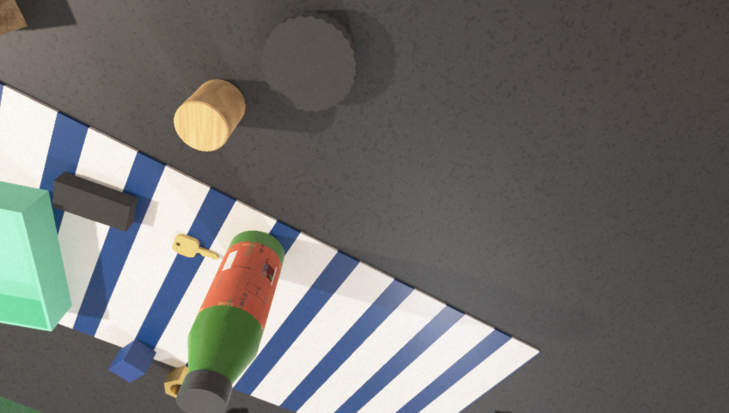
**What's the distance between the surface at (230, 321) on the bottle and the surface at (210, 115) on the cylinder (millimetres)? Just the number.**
132

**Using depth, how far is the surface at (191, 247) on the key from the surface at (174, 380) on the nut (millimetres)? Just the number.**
176

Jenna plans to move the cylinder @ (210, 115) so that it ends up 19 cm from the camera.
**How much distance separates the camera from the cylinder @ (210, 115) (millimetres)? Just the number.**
272

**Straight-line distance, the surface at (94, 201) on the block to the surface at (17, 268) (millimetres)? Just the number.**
133

